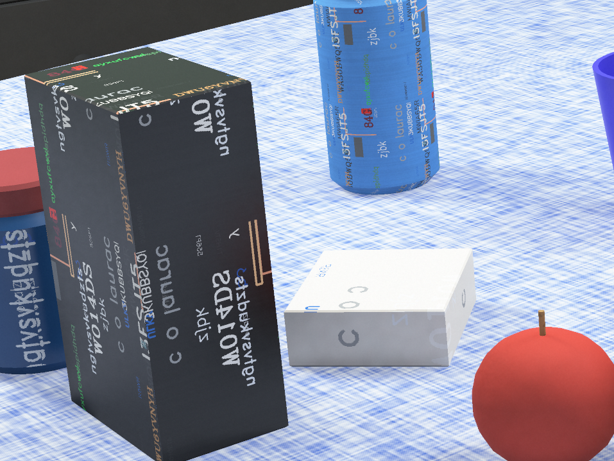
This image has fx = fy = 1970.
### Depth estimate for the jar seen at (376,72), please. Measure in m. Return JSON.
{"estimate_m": 1.12}

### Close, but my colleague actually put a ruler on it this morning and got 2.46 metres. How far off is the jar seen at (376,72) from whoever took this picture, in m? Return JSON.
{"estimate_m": 2.46}

